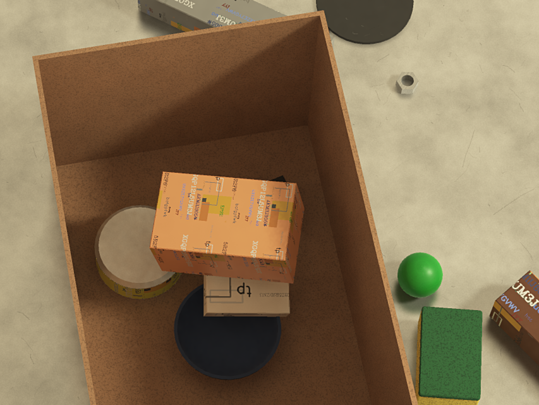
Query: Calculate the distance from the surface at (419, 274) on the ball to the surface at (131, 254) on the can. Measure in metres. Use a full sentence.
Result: The distance from the surface at (419, 274) on the ball to the surface at (131, 254) on the can is 0.27 m.
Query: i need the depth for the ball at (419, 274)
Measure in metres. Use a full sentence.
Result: The ball at (419, 274) has a depth from the camera of 1.81 m.
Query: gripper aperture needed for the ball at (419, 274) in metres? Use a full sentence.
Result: The span of the ball at (419, 274) from edge to edge is 0.04 m.
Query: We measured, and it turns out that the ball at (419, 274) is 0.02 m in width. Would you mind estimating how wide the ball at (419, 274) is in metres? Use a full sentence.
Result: The span of the ball at (419, 274) from edge to edge is 0.02 m.
